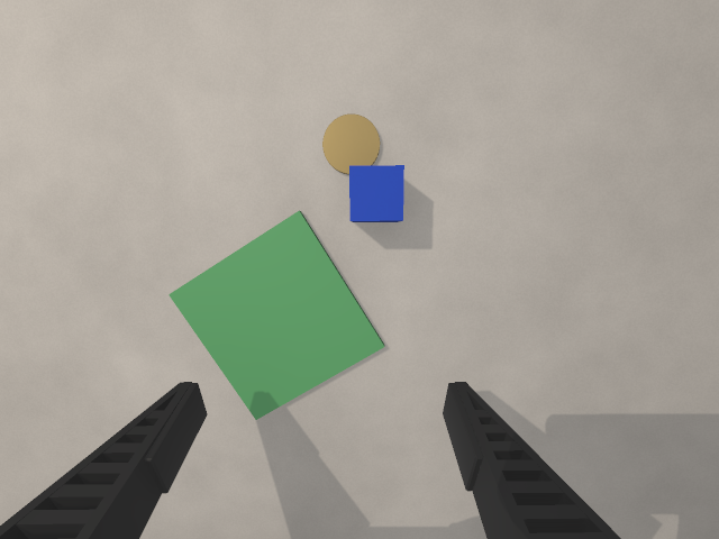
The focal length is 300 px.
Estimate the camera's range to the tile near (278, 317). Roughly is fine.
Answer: Depth: 13 centimetres.
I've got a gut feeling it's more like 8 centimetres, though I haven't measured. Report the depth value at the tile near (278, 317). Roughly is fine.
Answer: It's about 13 centimetres away.
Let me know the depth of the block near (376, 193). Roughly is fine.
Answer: Maybe 11 centimetres.
